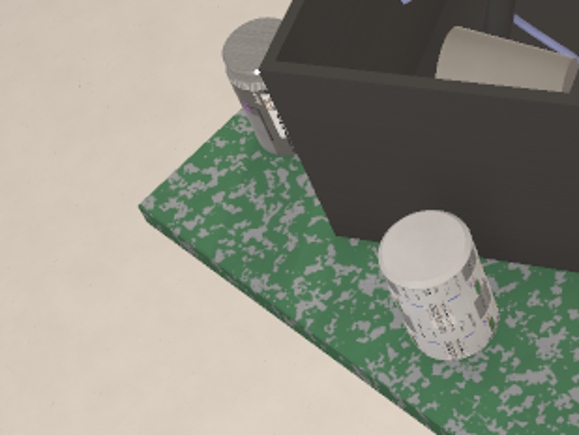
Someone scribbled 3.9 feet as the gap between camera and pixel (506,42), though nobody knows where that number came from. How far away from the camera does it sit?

4.6 feet

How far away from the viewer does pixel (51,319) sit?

8.8 feet

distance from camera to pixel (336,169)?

4.8 feet

